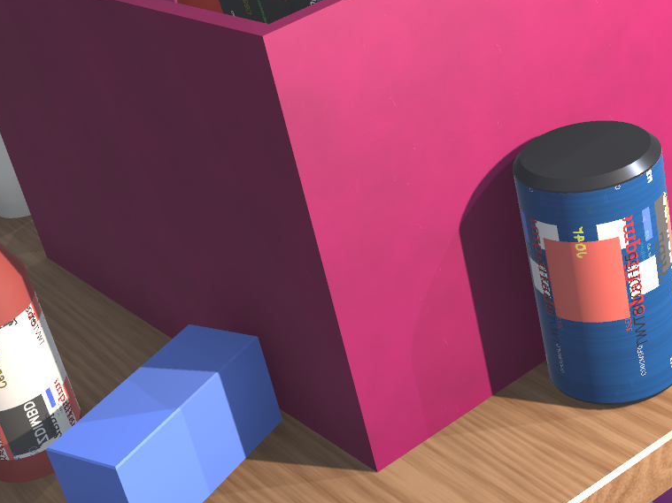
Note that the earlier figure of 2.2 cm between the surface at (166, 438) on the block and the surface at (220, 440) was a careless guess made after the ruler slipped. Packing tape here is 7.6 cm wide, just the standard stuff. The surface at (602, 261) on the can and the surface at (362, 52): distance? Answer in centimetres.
About 14.1 cm
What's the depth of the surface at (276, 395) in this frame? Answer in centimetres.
About 66.7 cm
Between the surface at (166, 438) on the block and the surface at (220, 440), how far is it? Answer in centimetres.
About 4 cm
